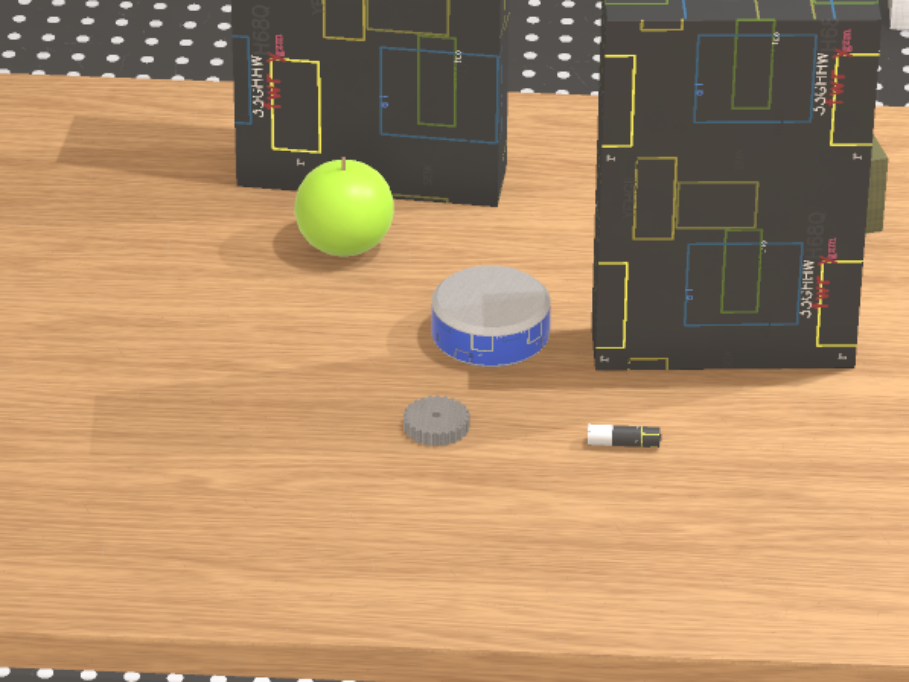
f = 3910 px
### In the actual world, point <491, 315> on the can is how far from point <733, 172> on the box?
Approximately 0.21 meters

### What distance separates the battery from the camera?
Approximately 2.69 meters

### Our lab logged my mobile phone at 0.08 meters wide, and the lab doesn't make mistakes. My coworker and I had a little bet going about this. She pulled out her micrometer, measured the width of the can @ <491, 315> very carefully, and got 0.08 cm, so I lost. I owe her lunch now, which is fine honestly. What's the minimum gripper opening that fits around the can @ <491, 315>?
Roughly 0.08 meters. The 0.08 cm figure must have the wrong number or unit.

